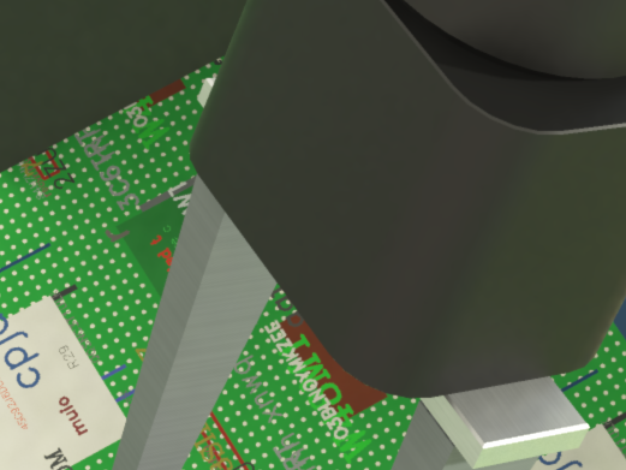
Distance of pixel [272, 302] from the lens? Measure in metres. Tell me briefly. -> 2.107 metres or so.
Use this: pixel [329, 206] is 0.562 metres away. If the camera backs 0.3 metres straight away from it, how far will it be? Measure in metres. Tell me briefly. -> Going by the figure you gave, it's 0.862 metres.
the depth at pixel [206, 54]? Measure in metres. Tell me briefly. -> Depth: 2.167 metres.
